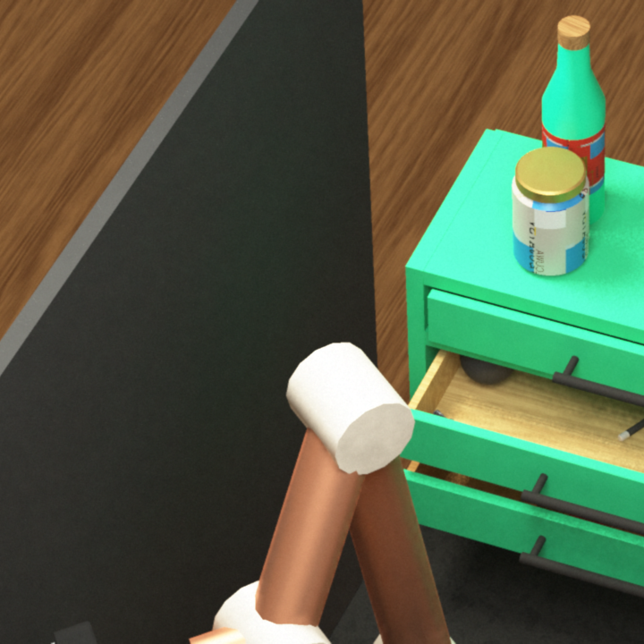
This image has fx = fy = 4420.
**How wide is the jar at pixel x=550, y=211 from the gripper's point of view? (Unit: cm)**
7

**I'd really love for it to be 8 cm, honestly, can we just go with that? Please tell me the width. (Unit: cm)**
7

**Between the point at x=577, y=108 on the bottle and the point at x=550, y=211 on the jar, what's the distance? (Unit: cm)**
10

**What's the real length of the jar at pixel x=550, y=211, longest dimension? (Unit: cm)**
12

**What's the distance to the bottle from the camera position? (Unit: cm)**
415

